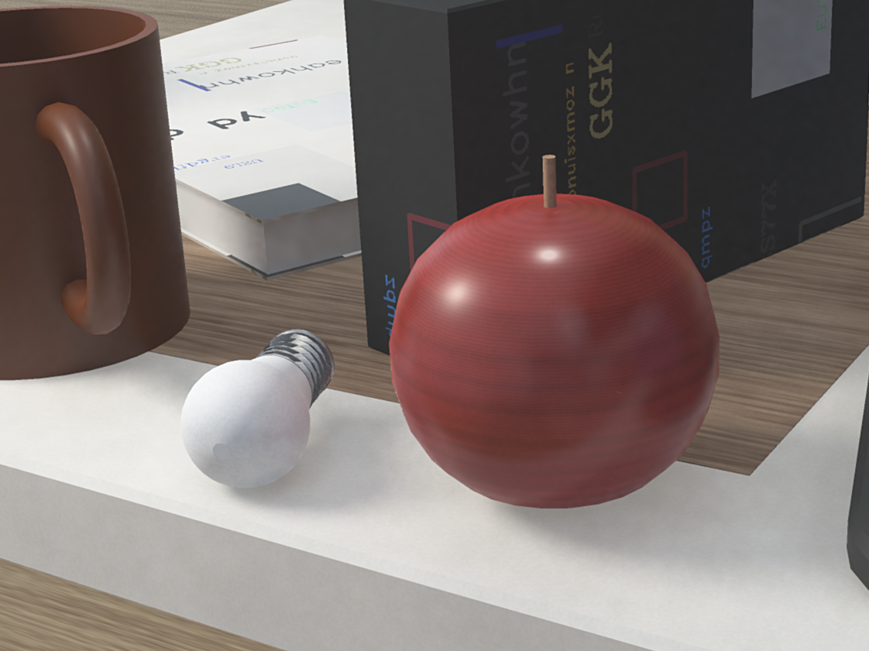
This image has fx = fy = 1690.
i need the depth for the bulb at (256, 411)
roughly 13.7 inches
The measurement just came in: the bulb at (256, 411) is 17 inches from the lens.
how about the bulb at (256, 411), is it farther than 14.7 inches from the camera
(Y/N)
Y
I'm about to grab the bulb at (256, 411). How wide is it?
roughly 1.2 inches
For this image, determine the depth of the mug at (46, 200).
roughly 19.9 inches
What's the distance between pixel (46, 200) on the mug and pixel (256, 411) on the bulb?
roughly 4.7 inches
